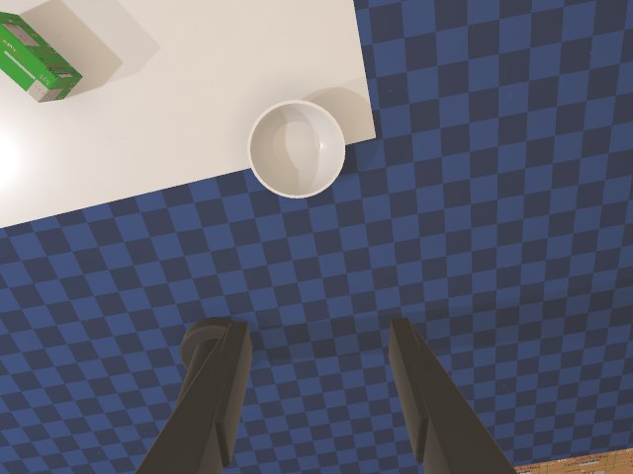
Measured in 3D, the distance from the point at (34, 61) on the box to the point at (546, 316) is 63 cm.
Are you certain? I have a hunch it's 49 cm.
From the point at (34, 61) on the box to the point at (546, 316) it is 63 cm.
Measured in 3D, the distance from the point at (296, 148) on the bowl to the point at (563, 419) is 58 cm.
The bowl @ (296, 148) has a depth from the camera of 41 cm.
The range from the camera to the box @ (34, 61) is 33 cm.
